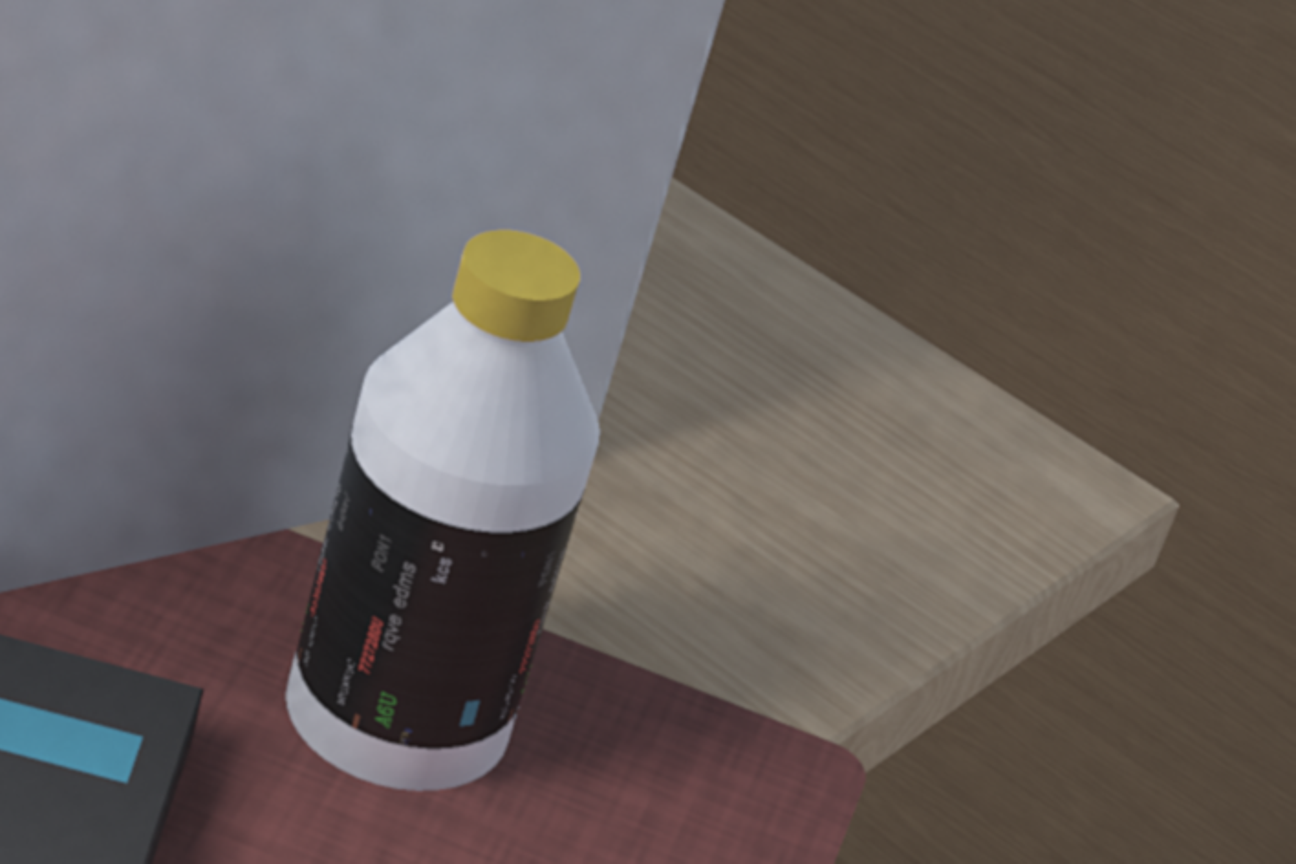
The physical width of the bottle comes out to 6.1 centimeters.
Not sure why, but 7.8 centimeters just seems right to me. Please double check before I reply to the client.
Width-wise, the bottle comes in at 6.1 centimeters.
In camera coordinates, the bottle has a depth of 91.8 centimeters.
